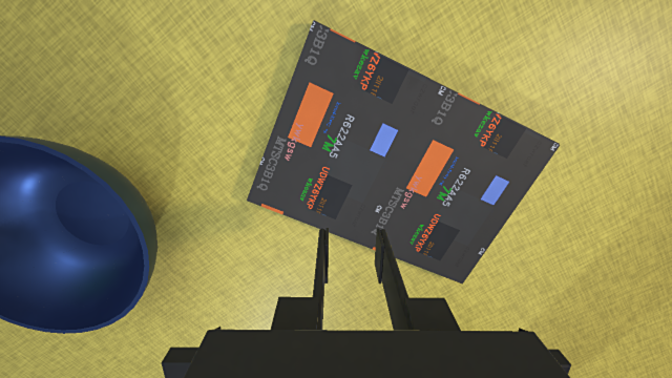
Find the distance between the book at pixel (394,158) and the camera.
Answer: Along the camera's viewing axis, the book at pixel (394,158) is 19.6 centimeters out.
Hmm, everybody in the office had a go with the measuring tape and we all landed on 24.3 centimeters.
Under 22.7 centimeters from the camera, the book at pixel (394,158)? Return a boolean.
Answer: False
